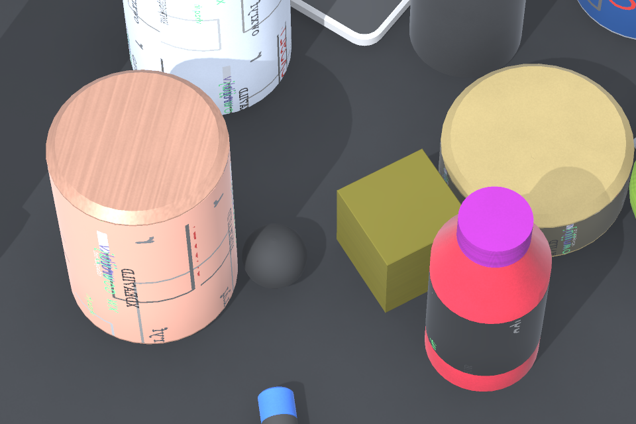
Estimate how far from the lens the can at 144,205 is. Roughly 95 cm.
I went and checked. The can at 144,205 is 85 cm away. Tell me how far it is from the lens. 85 cm.
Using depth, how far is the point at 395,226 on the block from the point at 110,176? Roughly 12 cm.
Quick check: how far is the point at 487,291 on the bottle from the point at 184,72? Roughly 16.9 cm.
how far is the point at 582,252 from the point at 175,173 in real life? Roughly 18.5 cm.
